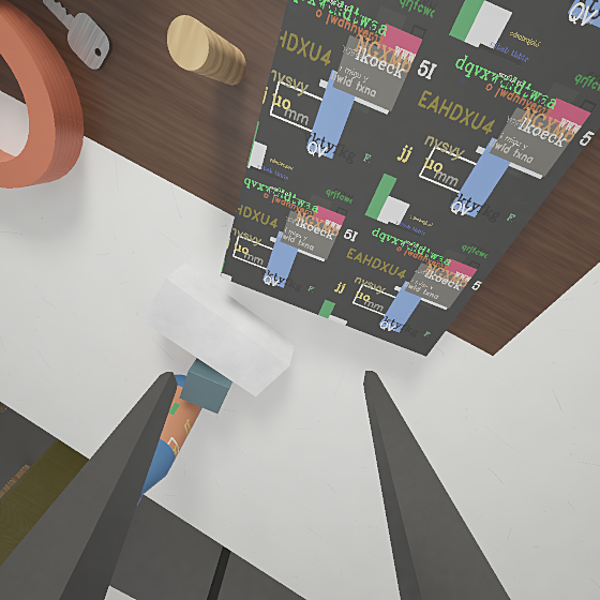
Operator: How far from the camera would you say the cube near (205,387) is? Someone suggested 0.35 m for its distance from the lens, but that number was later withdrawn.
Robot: 0.267 m
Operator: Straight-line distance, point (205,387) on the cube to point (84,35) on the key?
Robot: 0.25 m
